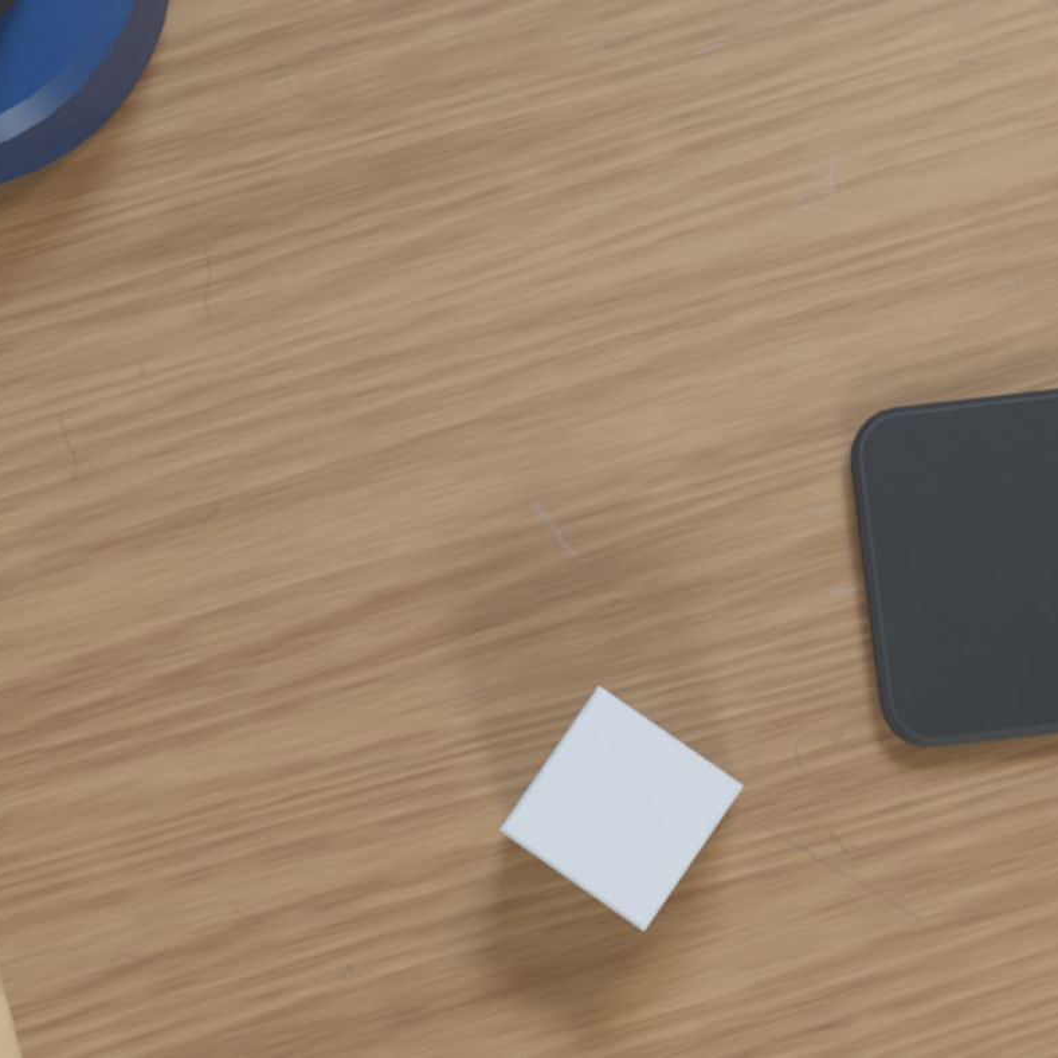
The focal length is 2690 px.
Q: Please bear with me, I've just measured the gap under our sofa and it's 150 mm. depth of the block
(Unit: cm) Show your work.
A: True size: about 3.4 cm
Opposite edges: (550, 759), (692, 857)
Apparent size = sqrt((692 - 550)^2 + (857 - 759)^2) = 173 px
Depth = focal length * true size / apparent size = 2690 * 3.4 / 173 = 52.9 cm
